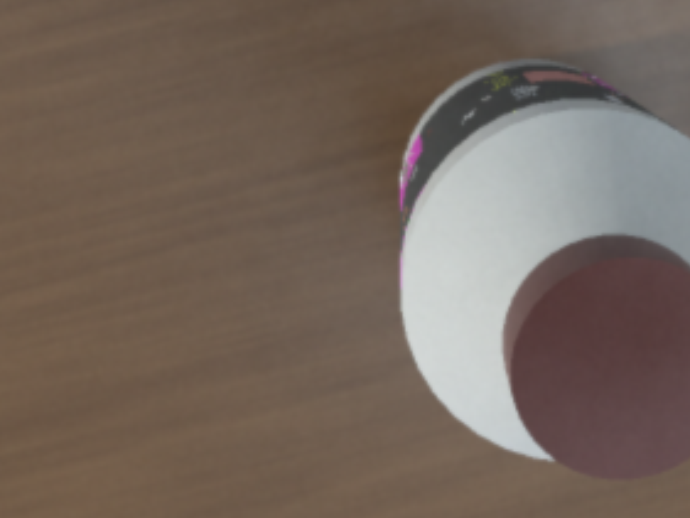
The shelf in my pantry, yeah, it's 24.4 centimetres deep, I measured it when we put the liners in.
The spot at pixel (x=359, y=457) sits 29.5 centimetres from the camera.
